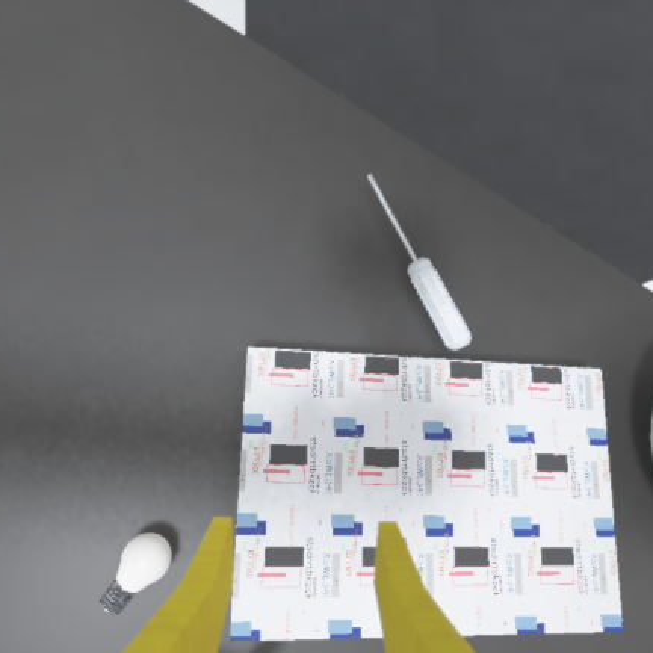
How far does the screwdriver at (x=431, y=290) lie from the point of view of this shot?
31.4 centimetres
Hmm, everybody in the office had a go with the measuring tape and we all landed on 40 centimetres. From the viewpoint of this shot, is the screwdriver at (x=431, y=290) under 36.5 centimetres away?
No
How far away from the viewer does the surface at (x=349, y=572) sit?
32 centimetres
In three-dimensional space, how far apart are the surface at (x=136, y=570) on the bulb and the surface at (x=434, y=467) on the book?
22.5 centimetres
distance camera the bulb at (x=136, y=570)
29.9 centimetres
